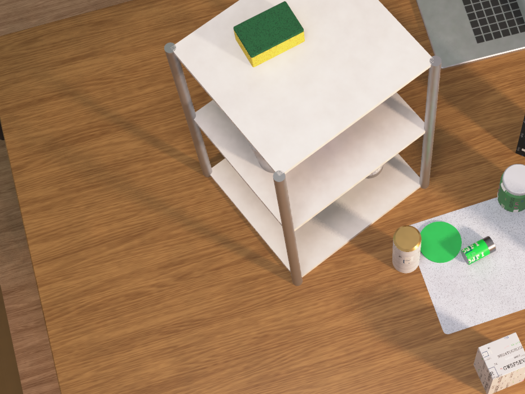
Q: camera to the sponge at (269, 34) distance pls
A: 211 cm
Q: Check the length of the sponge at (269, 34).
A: 10 cm
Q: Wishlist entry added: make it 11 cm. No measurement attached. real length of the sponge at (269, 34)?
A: 10 cm
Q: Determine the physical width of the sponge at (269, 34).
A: 7 cm
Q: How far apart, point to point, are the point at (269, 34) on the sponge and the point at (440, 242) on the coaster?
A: 66 cm
